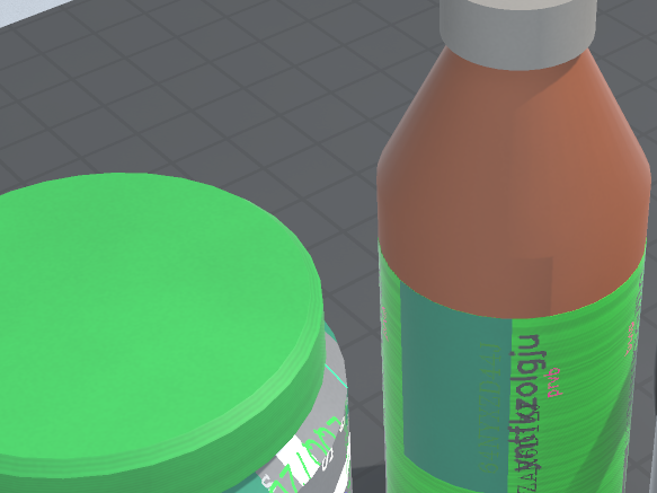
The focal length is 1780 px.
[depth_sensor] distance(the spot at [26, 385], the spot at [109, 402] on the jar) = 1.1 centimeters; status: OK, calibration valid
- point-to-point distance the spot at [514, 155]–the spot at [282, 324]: 6.4 centimeters
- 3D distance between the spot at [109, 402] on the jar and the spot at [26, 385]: 1.1 centimeters
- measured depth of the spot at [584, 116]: 27.5 centimeters
